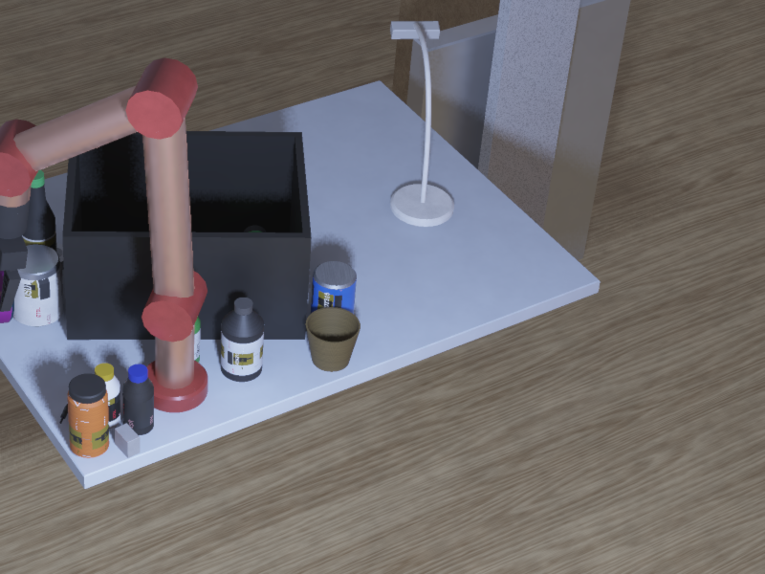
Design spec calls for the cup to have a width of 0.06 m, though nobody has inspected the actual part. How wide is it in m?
0.08
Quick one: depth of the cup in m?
3.1
